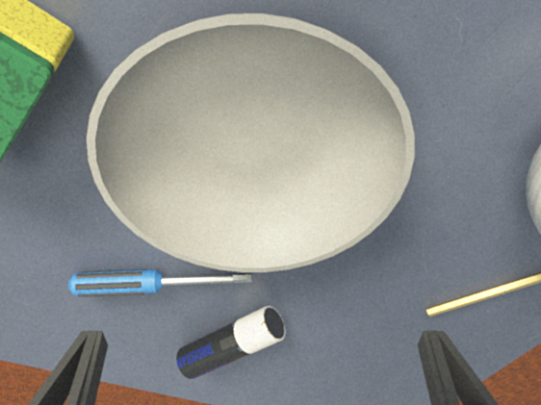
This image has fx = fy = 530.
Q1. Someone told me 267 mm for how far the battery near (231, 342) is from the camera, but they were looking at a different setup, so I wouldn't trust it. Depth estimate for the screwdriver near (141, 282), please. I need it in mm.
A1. 275

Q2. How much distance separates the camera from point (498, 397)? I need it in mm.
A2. 2312

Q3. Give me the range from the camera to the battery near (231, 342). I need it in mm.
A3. 303

